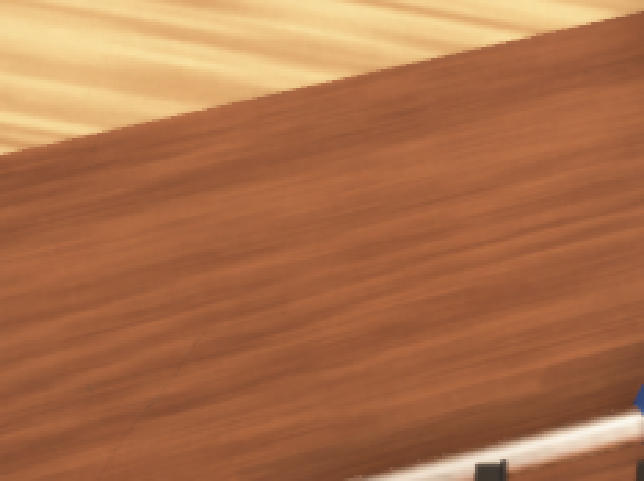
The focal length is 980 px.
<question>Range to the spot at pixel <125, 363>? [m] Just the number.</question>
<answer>0.215</answer>
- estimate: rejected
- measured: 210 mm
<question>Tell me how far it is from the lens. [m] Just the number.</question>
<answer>0.21</answer>
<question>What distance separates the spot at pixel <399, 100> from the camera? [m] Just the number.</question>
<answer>0.21</answer>
